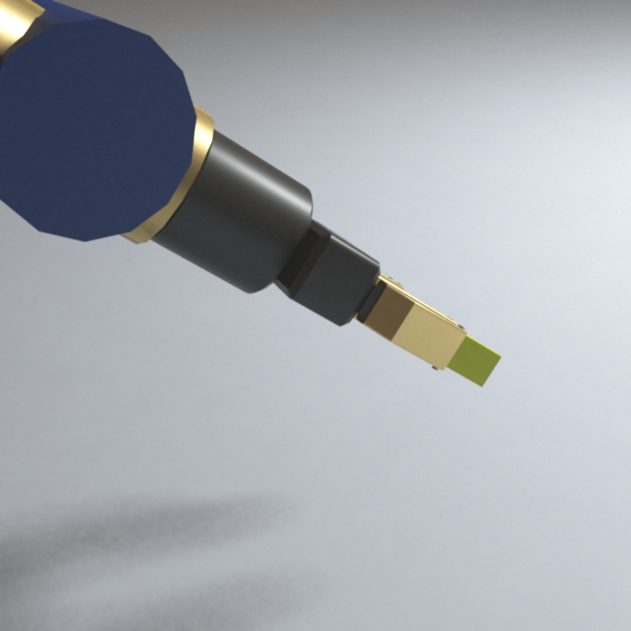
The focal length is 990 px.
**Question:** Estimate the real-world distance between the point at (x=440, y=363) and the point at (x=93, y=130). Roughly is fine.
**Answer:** 0.23m

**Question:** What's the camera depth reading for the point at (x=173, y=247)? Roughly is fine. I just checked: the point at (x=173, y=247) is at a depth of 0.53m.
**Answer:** 0.53m

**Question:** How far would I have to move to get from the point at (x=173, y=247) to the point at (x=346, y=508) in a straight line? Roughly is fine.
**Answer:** 0.23m

